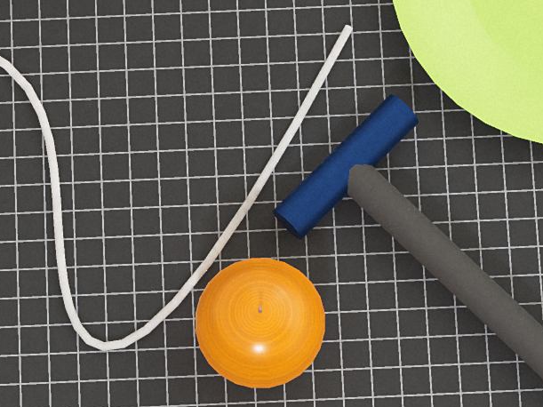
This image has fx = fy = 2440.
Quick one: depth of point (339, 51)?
1.62 m, roughly.
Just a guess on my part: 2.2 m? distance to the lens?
About 1.62 m.
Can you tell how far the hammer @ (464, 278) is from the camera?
Roughly 1.57 m from the viewpoint.
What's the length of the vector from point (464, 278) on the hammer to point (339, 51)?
Around 0.18 m, point to point.
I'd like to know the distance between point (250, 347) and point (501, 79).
I'd say 0.26 m.
